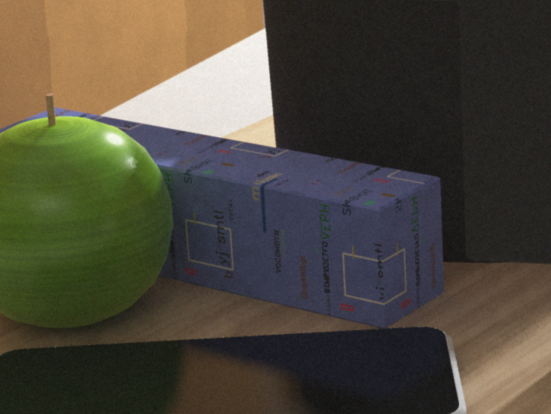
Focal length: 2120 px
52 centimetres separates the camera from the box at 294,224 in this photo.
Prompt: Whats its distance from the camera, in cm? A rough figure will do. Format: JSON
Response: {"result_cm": 52}

